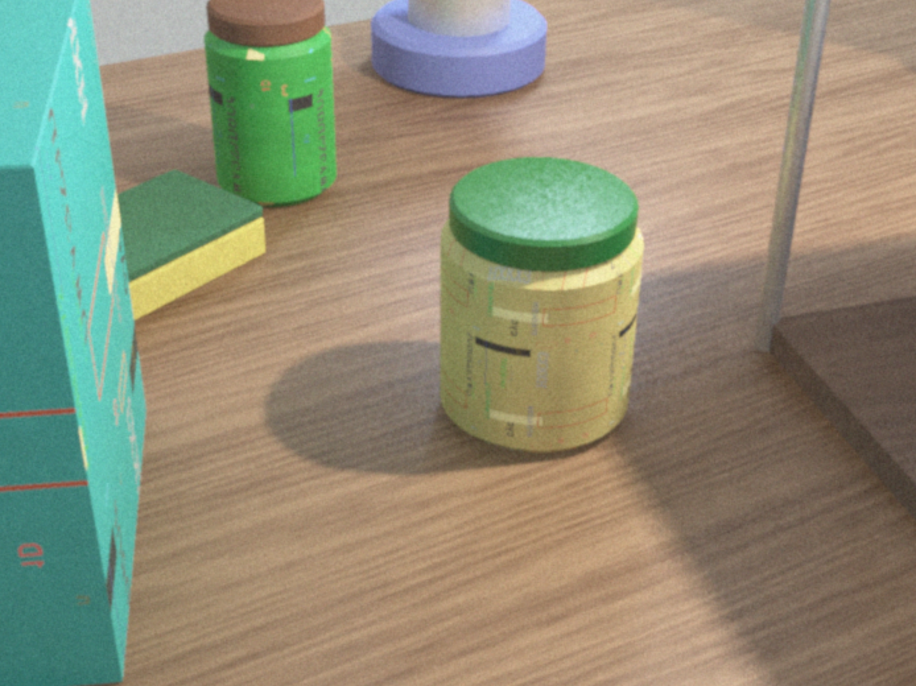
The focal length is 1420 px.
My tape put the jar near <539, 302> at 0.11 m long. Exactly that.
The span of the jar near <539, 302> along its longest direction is 0.11 m.
